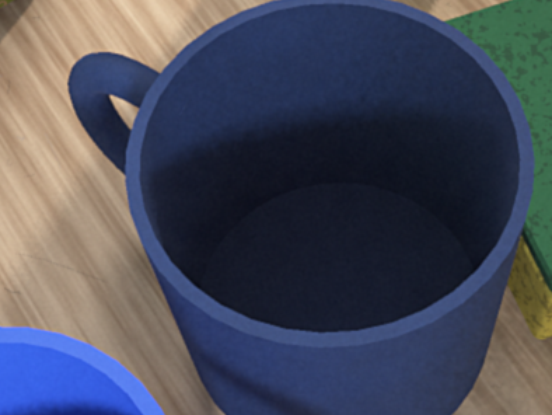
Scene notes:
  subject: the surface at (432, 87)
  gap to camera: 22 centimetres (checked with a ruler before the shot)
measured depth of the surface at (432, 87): 22 centimetres
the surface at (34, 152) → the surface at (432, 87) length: 11.7 centimetres
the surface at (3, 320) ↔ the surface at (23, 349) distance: 9.8 centimetres
